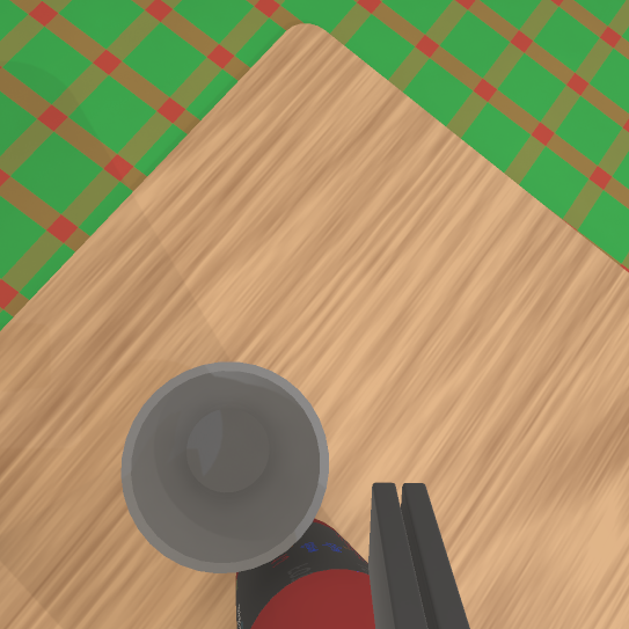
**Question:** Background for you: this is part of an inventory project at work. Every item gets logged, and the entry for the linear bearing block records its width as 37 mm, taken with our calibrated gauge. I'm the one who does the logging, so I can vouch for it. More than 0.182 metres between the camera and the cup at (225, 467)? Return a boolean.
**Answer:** True

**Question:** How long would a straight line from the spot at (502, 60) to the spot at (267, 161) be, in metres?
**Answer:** 0.16 metres.

